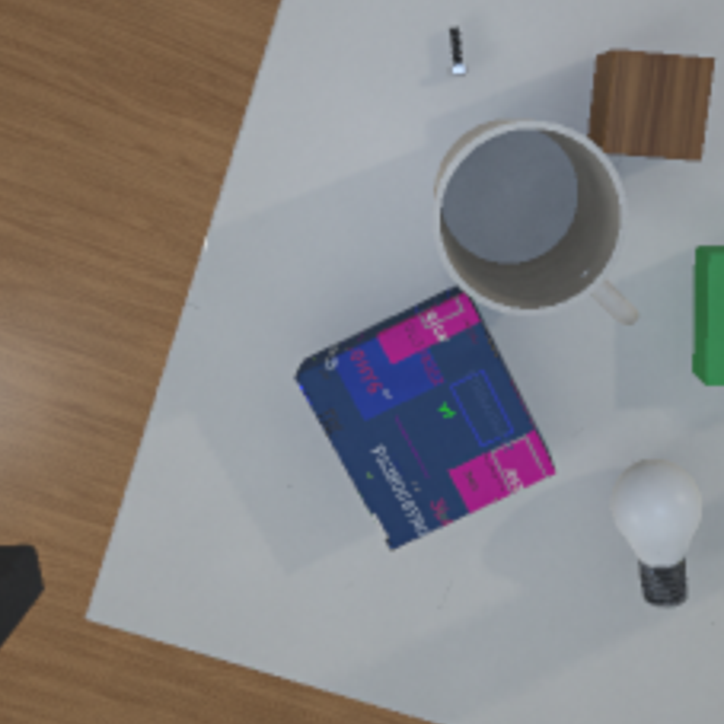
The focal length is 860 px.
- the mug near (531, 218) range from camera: 17.6 inches
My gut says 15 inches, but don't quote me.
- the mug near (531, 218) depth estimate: 17.6 inches
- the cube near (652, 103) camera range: 15 inches
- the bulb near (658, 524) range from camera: 17.4 inches
